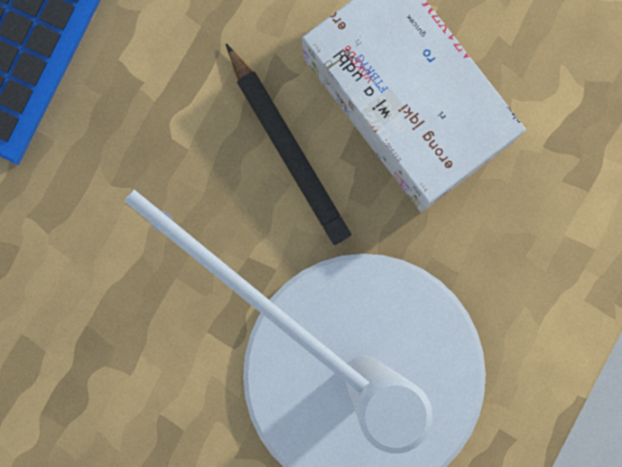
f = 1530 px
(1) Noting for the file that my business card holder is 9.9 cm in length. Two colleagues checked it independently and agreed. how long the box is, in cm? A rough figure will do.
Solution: Approximately 12 cm
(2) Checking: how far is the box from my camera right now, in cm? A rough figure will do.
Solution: Approximately 87 cm
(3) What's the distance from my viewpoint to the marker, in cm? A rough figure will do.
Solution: Approximately 92 cm
